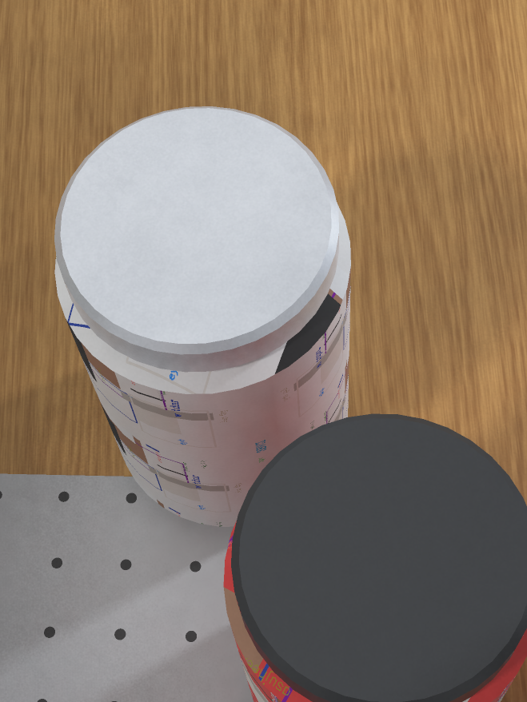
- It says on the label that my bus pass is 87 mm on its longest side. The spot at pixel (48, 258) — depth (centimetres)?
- The spot at pixel (48, 258) sits 51.8 cm from the camera.
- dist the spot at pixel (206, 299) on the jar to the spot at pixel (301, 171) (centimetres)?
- The straight-line distance between the spot at pixel (206, 299) on the jar and the spot at pixel (301, 171) is 4.5 cm.
